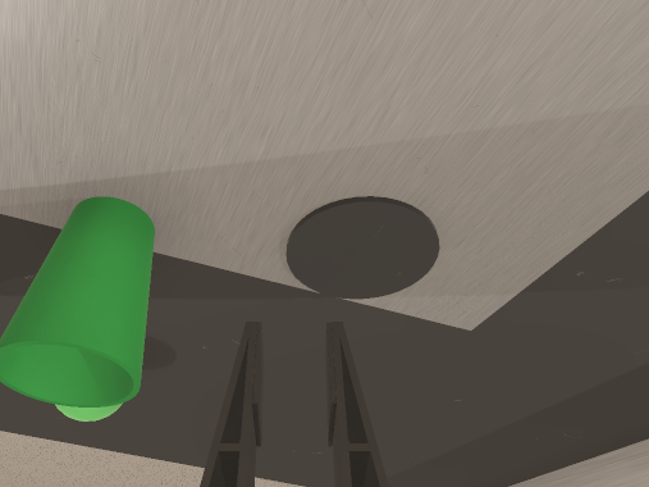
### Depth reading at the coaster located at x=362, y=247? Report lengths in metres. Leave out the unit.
0.31

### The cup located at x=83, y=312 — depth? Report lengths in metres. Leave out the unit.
0.224

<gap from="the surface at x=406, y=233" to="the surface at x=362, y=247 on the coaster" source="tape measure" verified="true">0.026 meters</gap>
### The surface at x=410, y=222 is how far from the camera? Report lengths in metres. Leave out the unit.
0.291

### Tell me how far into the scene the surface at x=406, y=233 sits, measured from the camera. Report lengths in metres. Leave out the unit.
0.298

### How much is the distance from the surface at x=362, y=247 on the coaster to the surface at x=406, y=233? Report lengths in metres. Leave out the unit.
0.026

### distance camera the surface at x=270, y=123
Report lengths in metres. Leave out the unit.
0.243

